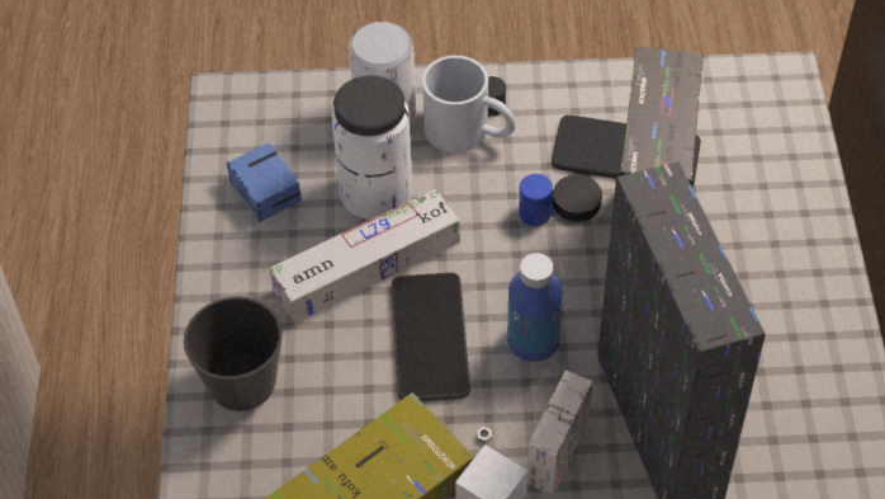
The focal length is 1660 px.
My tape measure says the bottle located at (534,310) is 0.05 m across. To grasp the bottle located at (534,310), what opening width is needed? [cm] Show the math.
Actual size ≈ 5.0 cm (your figure)
No estimate is needed, so the answer is 5.0 cm.
